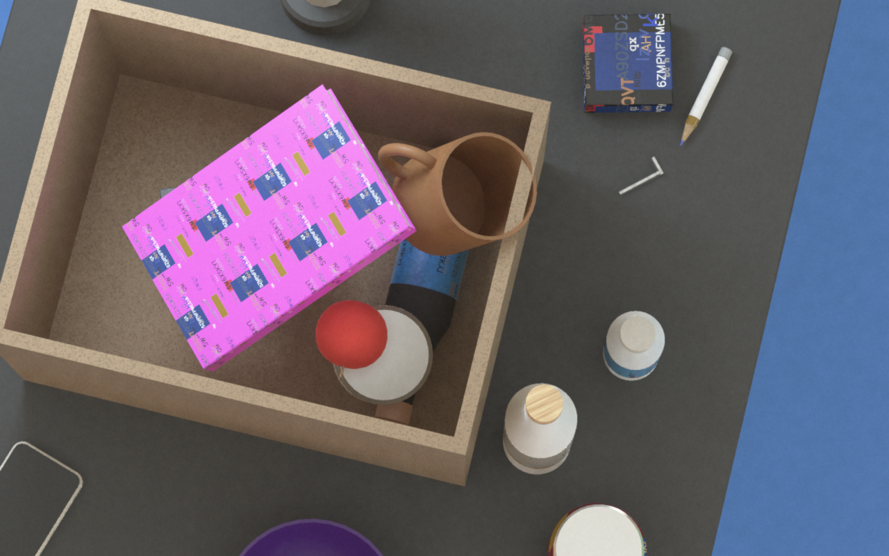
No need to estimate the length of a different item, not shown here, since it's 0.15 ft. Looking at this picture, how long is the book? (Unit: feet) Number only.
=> 0.7
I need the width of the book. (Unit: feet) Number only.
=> 0.5
